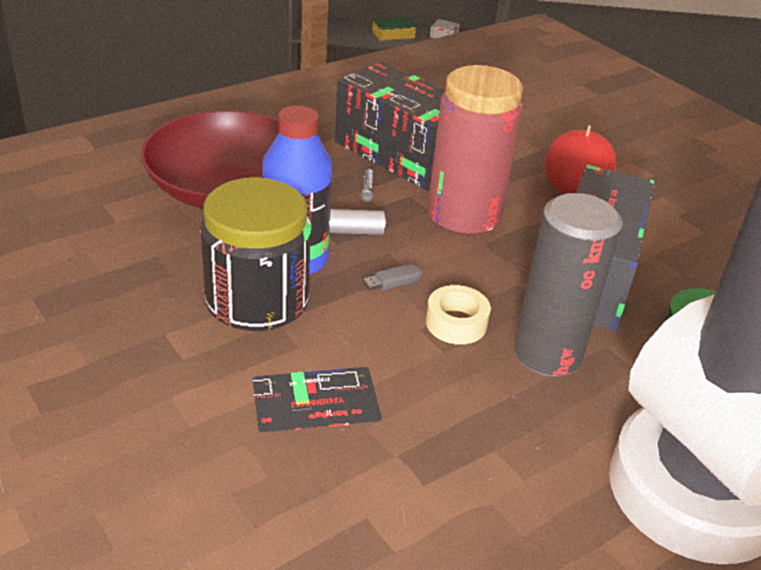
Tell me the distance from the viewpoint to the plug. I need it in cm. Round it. 74 centimetres
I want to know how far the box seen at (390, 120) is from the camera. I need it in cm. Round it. 85 centimetres
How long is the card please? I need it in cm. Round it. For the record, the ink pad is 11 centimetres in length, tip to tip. 9 centimetres
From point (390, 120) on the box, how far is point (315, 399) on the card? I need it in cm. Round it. 33 centimetres
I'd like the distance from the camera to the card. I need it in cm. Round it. 64 centimetres
